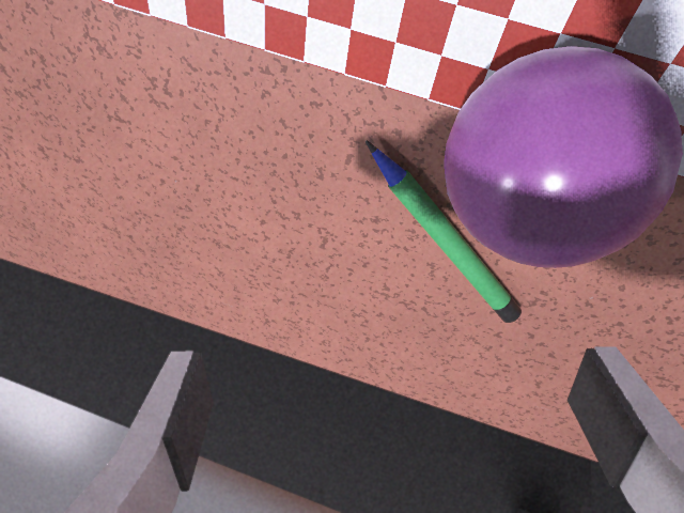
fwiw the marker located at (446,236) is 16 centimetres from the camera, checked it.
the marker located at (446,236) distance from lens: 16 centimetres.
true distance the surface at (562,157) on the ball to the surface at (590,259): 2.7 centimetres.
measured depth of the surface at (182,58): 15.4 centimetres.
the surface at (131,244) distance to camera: 24.6 centimetres.
